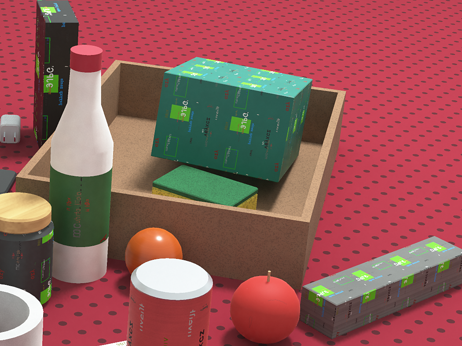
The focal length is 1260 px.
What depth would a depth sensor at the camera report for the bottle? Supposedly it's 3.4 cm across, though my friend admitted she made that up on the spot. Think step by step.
True size: about 5.9 cm
Edges: (50, 162), (112, 165)
Apparent size = sqrt((112 - 50)^2 + (165 - 162)^2) = 62 px
Depth = focal length * true size / apparent size = 1260 * 5.9 / 62 = 119.9 cm
